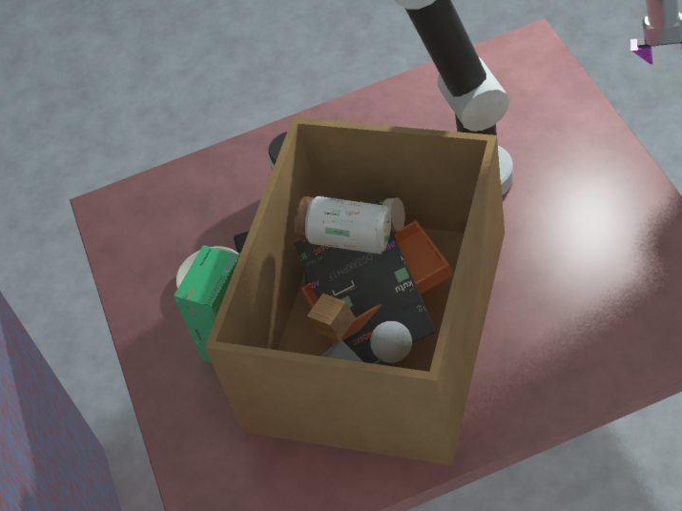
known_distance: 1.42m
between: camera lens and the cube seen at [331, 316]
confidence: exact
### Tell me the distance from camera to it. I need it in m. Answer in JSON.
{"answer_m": 1.42}

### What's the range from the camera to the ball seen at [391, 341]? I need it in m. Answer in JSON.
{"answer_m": 1.43}

